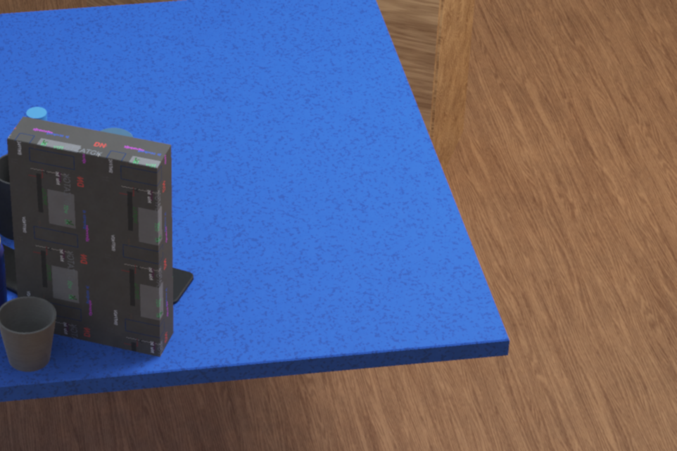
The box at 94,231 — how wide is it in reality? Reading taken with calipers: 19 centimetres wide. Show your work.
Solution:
Physical size = 19.0 cm (given)
There's nothing to calculate: the width is 19.0 cm.
